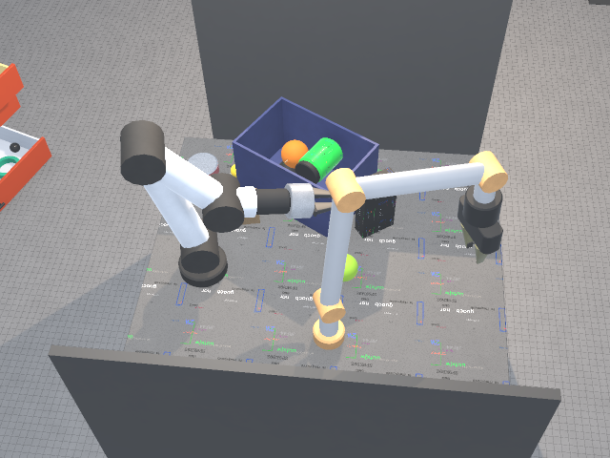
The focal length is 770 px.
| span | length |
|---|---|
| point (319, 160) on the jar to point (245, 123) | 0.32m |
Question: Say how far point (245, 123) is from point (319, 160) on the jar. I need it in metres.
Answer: 0.32m

